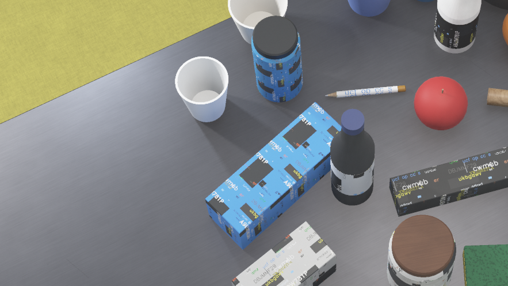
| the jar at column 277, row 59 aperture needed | 0.07 m |
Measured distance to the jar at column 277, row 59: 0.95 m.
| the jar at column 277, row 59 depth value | 0.95 m |
